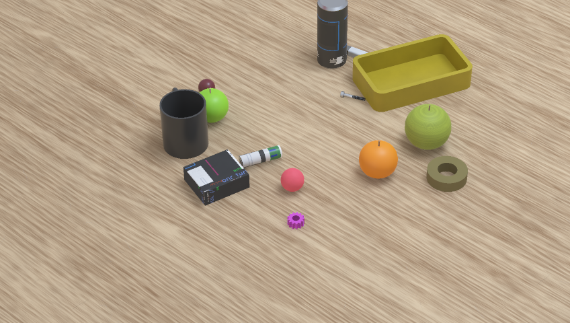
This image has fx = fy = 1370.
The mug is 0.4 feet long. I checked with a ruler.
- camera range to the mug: 7.8 feet
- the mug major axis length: 0.4 feet
